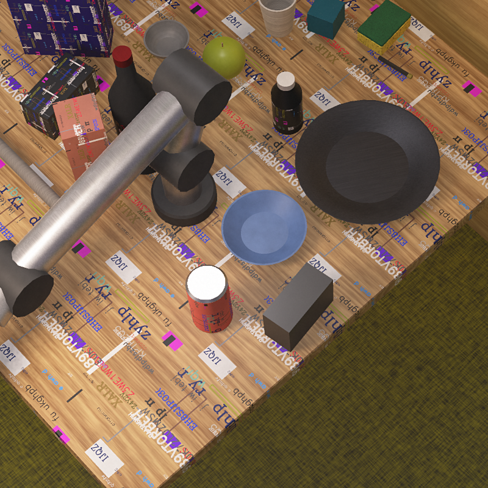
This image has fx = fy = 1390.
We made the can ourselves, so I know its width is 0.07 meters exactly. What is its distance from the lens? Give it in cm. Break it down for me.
Physical size: about 7.0 cm (your figure)
Edge pixels: (188, 302), (229, 295)
Apparent size = sqrt((229 - 188)^2 + (302 - 295)^2) = 42 px
Depth = focal length * physical size / apparent size = 1390 * 7.0 / 42 = 231.7 cm
